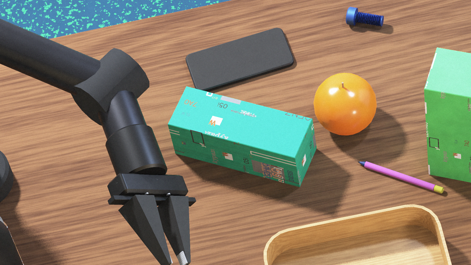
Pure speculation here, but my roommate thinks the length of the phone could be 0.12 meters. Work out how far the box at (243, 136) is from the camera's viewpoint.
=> about 2.33 meters
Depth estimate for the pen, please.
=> about 2.34 meters
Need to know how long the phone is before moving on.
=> about 0.14 meters
